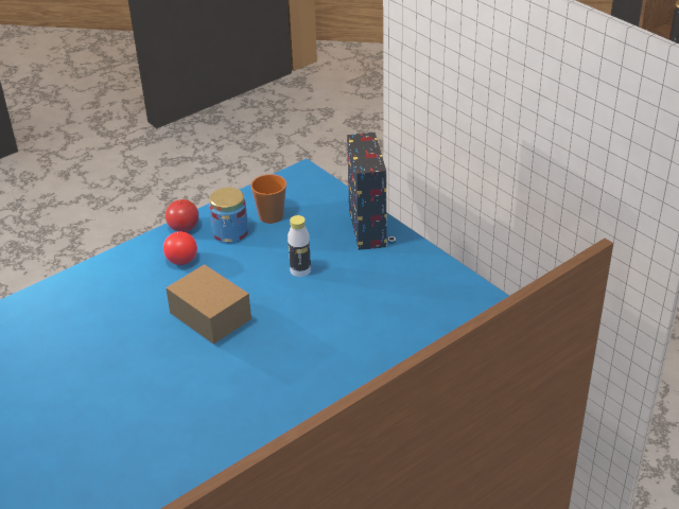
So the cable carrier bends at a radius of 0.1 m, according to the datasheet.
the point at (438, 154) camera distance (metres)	2.6
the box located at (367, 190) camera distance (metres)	2.2
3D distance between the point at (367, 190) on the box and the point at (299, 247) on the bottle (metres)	0.2
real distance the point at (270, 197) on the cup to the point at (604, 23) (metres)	0.8
